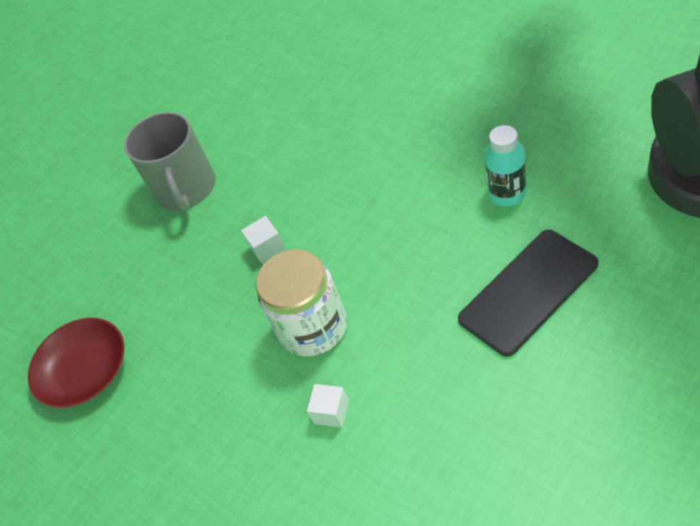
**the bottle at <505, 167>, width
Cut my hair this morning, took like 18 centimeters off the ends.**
4.5 centimeters

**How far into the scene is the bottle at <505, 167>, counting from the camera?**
88.4 centimeters

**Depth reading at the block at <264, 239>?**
93.4 centimeters

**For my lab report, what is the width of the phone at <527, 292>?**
7.6 centimeters

